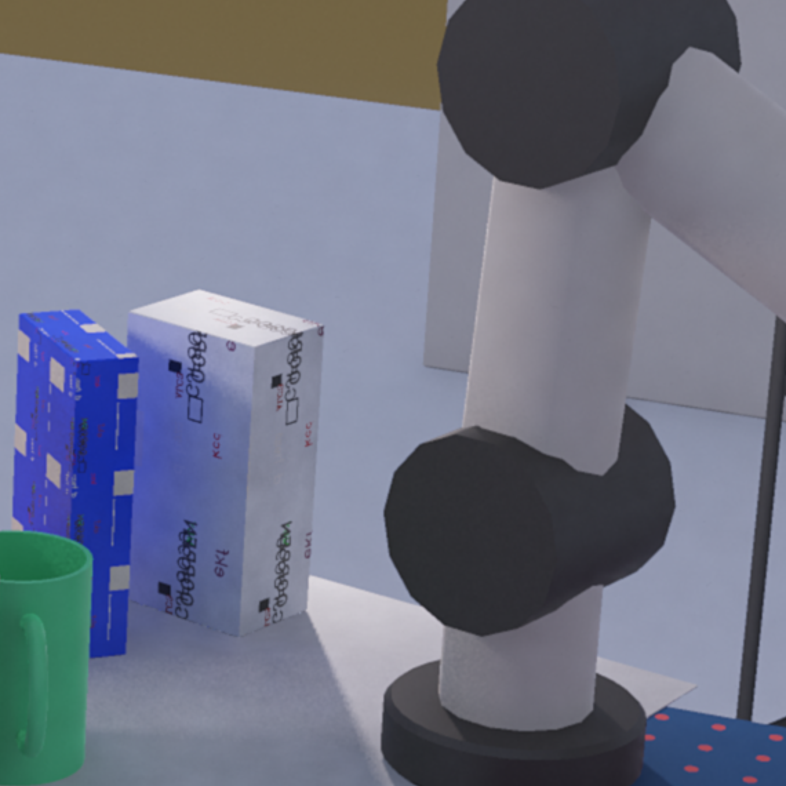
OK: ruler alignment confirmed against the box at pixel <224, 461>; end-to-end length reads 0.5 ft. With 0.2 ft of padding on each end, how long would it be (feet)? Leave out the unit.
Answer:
0.9
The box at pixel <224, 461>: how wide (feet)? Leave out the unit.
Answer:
0.3
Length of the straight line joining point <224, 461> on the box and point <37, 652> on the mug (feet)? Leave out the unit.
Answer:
0.7
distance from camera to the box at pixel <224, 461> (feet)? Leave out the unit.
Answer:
5.9
